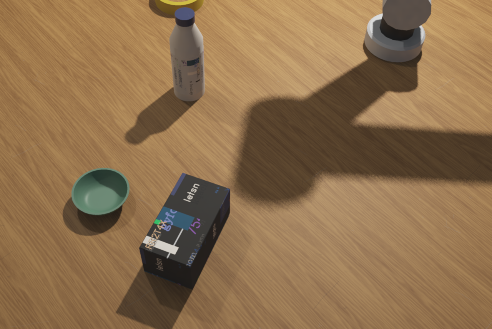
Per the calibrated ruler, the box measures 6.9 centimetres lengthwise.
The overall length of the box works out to 6.9 centimetres.
